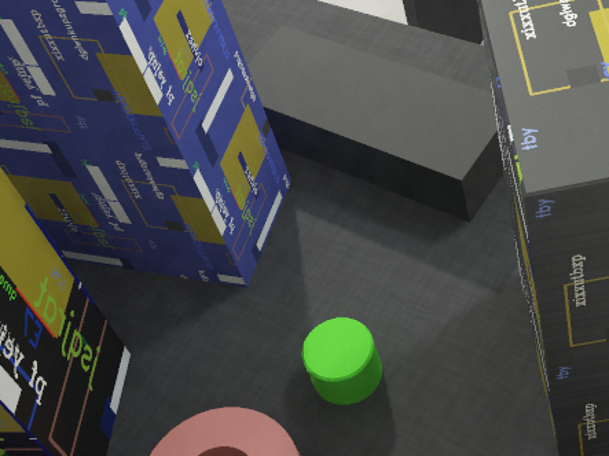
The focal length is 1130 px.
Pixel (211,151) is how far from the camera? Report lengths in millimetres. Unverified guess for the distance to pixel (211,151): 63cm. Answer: approx. 472 mm
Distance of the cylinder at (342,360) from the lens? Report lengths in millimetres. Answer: approx. 462 mm
